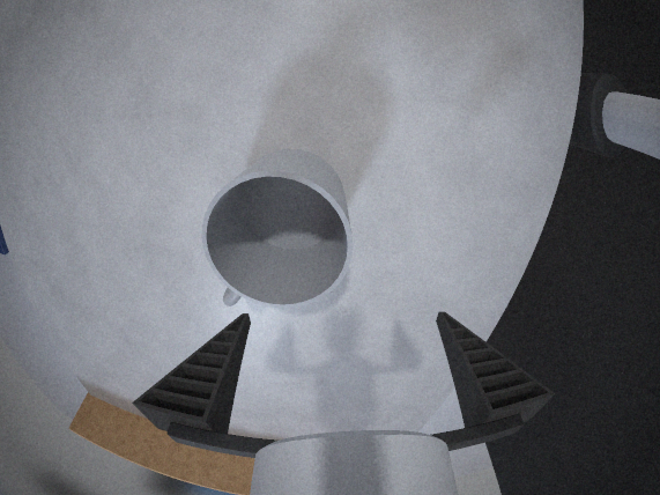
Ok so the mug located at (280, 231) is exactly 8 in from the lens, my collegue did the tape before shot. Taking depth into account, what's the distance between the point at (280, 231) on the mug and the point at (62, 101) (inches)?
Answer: 9.8
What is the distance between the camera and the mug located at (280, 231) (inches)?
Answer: 8
